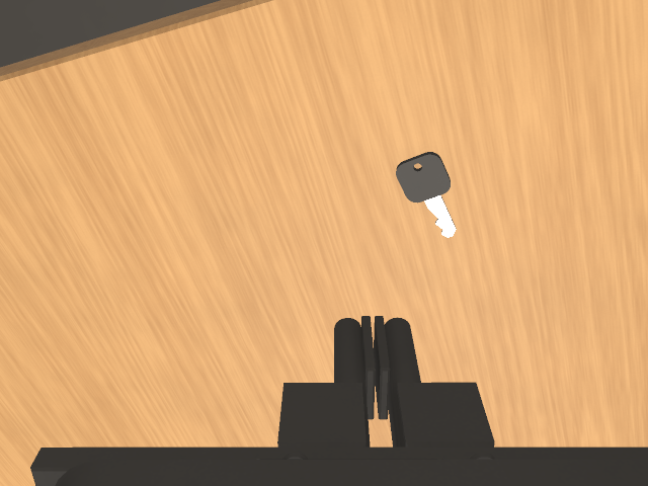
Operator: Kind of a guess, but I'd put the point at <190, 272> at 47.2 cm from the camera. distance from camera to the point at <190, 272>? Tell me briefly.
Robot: Depth: 35.4 cm.
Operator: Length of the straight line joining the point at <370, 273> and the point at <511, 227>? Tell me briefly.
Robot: Estimated: 7.6 cm.
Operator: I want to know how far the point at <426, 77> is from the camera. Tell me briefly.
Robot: I'd say 27.5 cm.
